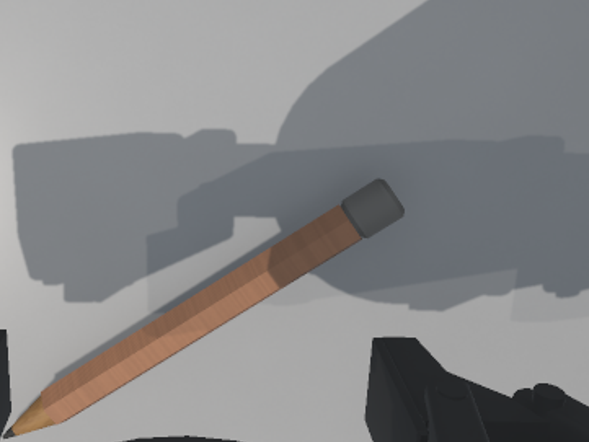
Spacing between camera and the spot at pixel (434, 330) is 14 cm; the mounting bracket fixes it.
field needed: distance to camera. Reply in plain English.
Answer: According to the information above, 14 cm.
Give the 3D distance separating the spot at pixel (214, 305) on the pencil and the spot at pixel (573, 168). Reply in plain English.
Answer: 6.7 cm
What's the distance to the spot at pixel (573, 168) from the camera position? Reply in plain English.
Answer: The camera is 13.2 cm from the spot at pixel (573, 168).
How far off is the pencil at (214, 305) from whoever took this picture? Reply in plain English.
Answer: That's 12.4 cm.
